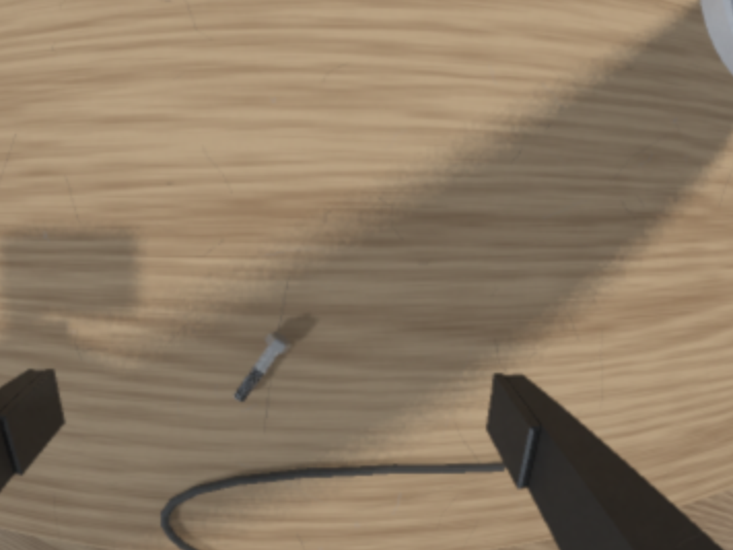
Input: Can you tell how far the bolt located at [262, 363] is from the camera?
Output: The scene depth at the bolt located at [262, 363] is 21.5 centimeters.
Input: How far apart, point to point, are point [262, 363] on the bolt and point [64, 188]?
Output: As the crow flies, point [262, 363] on the bolt to point [64, 188] is 11.4 centimeters.
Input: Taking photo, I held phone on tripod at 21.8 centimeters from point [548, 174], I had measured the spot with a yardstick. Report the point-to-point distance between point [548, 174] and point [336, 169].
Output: The distance from point [548, 174] to point [336, 169] is 9.4 centimeters.
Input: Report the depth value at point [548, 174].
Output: Point [548, 174] sits 21.8 centimeters from the camera.
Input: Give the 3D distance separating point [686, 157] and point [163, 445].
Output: The segment joining point [686, 157] and point [163, 445] has a length of 29.4 centimeters.
